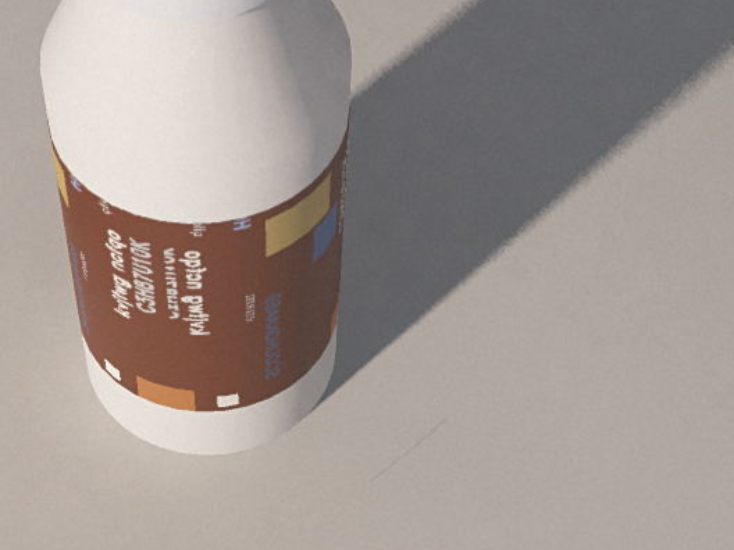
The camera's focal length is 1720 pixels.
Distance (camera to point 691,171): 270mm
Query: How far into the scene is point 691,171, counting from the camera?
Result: 270mm from the camera.
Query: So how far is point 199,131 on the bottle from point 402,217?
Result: It comes to 82mm.
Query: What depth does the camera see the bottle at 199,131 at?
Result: Depth: 184mm.
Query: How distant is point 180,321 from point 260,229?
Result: I get 20mm.
